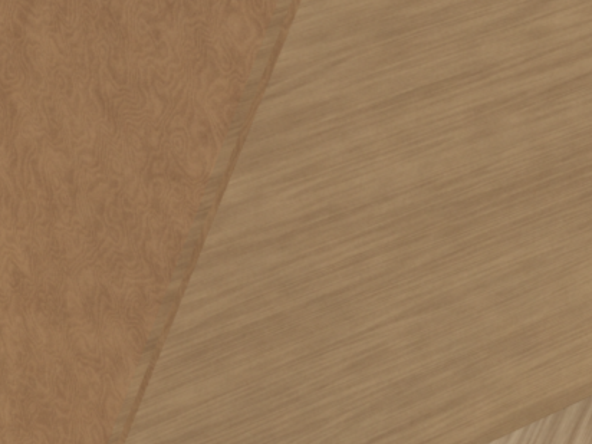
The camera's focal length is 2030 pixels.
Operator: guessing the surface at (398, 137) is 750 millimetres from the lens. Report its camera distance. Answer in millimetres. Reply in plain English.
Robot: The z-distance from the camera to the surface at (398, 137) is 728 millimetres.
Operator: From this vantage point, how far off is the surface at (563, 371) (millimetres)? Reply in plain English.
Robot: Measured from the camera, the surface at (563, 371) is 1077 millimetres away.
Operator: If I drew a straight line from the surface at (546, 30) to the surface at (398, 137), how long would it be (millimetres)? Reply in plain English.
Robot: Measured in 3D, the distance from the surface at (546, 30) to the surface at (398, 137) is 65 millimetres.
